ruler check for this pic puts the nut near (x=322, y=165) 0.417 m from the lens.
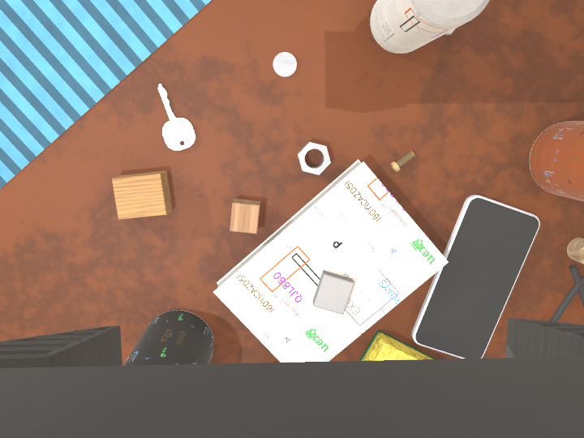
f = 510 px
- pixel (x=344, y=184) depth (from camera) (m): 0.407
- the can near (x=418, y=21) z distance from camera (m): 0.306
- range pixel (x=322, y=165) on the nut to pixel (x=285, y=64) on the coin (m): 0.086
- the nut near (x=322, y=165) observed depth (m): 0.417
